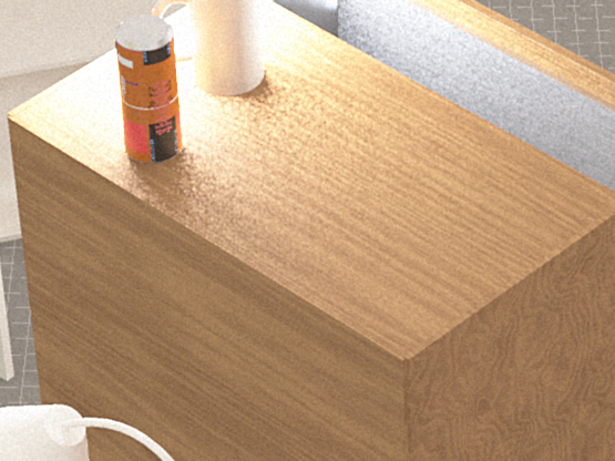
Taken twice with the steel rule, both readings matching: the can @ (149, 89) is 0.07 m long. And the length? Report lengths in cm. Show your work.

True size = 7.0 cm, as given
So the length is 7.0 cm.
